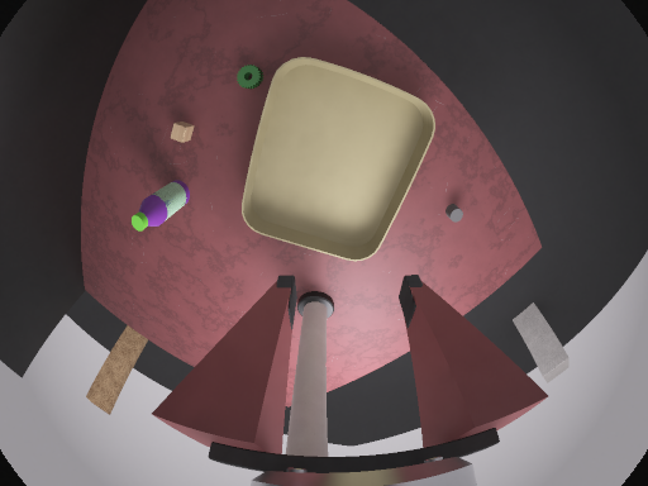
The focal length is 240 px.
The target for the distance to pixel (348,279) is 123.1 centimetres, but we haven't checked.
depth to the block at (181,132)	34.3 centimetres
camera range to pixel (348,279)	53.6 centimetres
